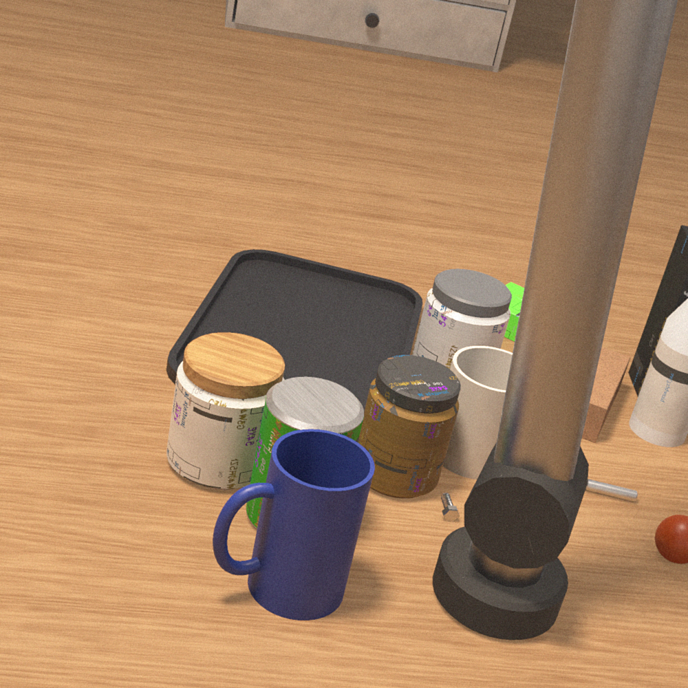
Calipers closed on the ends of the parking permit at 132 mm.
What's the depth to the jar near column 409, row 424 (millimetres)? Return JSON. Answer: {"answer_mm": 901}
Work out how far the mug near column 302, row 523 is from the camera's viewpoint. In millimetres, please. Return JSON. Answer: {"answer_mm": 755}
